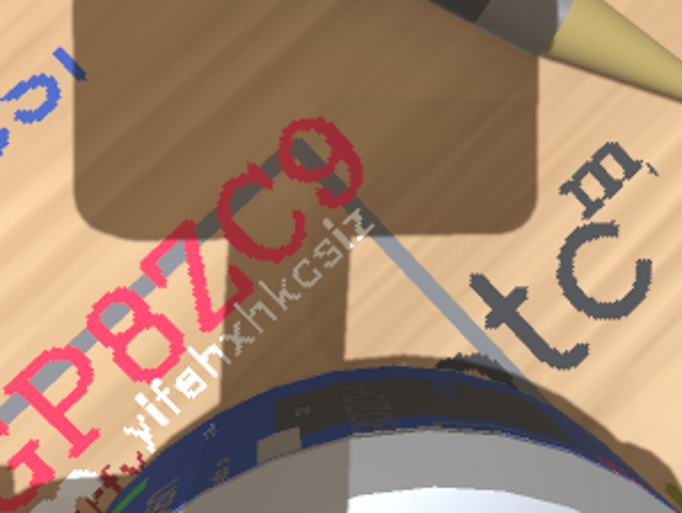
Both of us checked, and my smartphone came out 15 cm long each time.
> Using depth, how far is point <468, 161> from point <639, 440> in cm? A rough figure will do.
roughly 4 cm
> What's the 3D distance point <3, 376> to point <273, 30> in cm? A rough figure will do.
Roughly 5 cm.
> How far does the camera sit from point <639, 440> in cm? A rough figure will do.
Somewhere near 13 cm.
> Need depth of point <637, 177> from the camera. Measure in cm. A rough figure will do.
12 cm or so.
